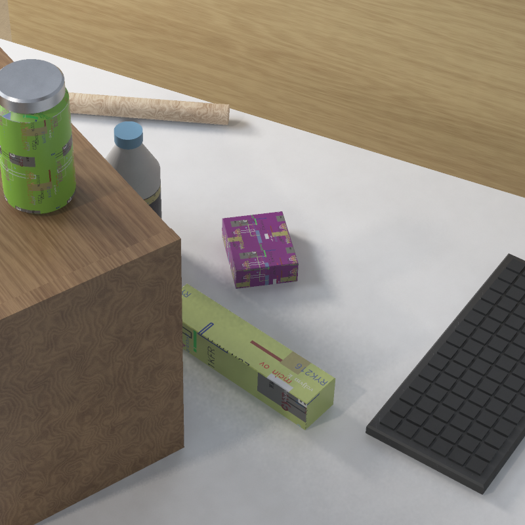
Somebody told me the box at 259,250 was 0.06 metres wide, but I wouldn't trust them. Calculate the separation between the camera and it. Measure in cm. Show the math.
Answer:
Real size ≈ 7.2 cm
Edge pixels: (226, 253), (292, 245)
Size in pixels = sqrt((292 - 226)^2 + (253 - 245)^2) = 66 px
Focal length ≈ 1520 px
Depth = focal length * real size / size in pixels = 1520 * 7.2 / 66 = 165.8 cm
